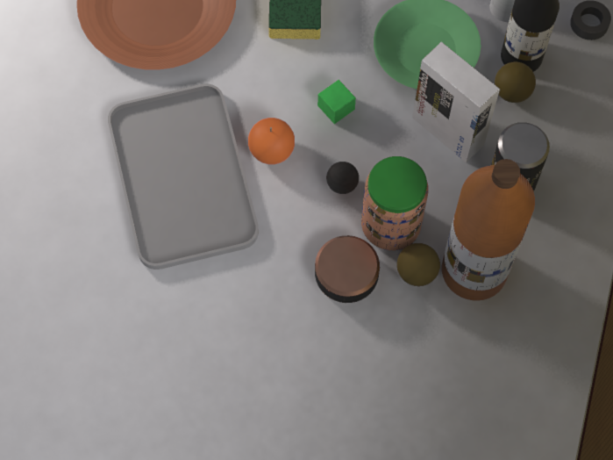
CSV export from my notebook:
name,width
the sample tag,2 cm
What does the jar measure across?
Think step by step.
Depth ≈ 175.8 cm
Opposite edges: (364, 198), (425, 208)
Size in the image = sqrt((425 - 364)^2 + (208 - 198)^2) = 62 px
Focal length ≈ 1390 px
Real size = depth * size in the image / focal length = 175.8 * 62 / 1390 = 7.8 cm
